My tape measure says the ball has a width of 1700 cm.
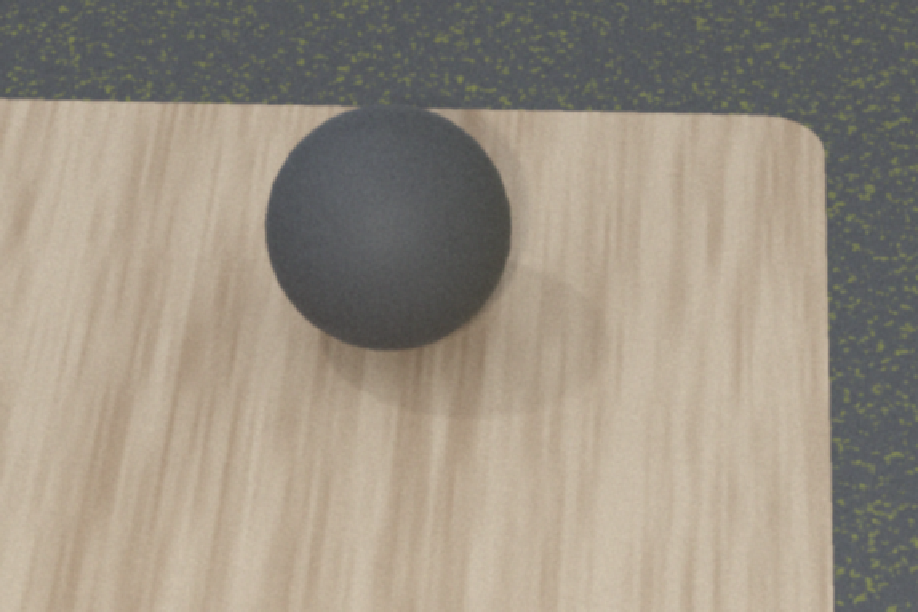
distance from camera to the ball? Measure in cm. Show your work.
1700 cm can't be right, so I'll go by the picture.
True size ≈ 5.6 cm
Edge pixels: (266, 227), (510, 227)
Size in pixels = 510 − 266 = 244 px
Focal length ≈ 3990 px
Distance = focal length × true size / size in pixels = 3990 × 5.6 / 244 = 91.6 cm
